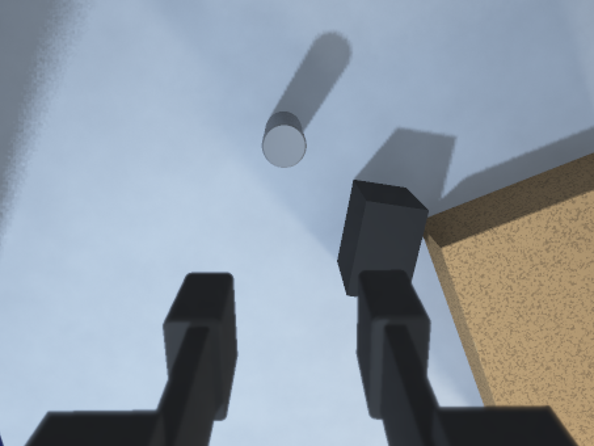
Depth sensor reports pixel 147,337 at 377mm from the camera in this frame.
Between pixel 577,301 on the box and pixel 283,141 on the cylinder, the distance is 207mm.
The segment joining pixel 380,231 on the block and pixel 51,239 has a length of 225mm.
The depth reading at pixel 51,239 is 352mm.
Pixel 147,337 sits 377mm from the camera.
